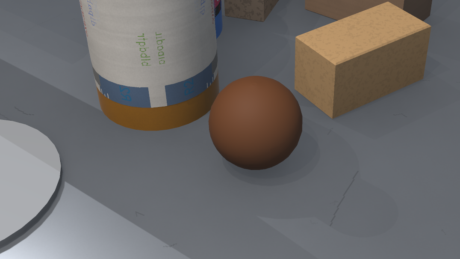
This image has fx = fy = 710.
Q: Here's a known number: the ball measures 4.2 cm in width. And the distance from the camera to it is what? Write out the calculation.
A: Actual size = 4.2 cm (from the question)
Opposite edges: (208, 122), (302, 122)
Size in pixels = 302 - 208 = 94 px
Depth = focal length · actual size / size in pixels = 710 · 4.2 / 94 = 31.7 cm
